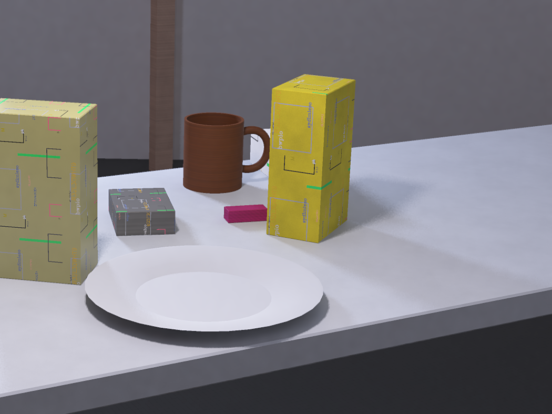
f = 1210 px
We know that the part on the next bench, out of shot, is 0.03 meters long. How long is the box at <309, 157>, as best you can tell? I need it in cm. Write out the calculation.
Distance from the camera ≈ 132.7 cm
Opposite edges: (304, 240), (314, 75)
Size in the image = sqrt((314 - 304)^2 + (240 - 75)^2) = 165 px
Physical size = distance from the camera * size in the image / focal length = 132.7 * 165 / 1210 = 18.1 cm
